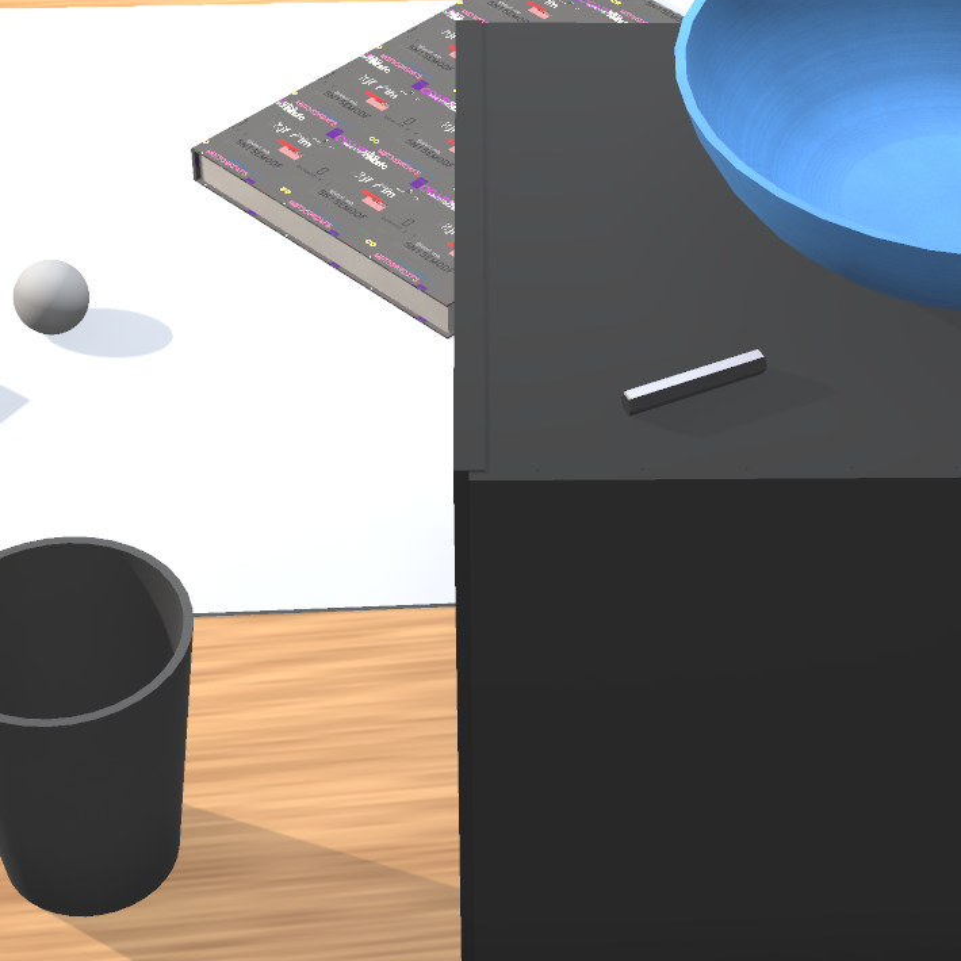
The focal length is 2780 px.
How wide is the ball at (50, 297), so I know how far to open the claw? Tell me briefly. 1.1 inches, roughly.
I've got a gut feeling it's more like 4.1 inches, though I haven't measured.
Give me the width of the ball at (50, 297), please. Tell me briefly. Roughly 1.1 inches.
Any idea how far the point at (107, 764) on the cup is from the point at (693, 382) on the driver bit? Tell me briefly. About 8.9 inches, straight-line.
